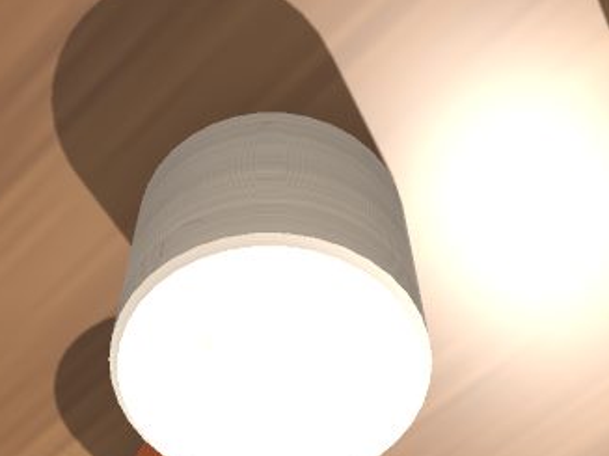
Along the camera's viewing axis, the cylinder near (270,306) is 12.5 centimeters out.
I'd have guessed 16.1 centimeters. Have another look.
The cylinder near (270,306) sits 12.5 centimeters from the camera.
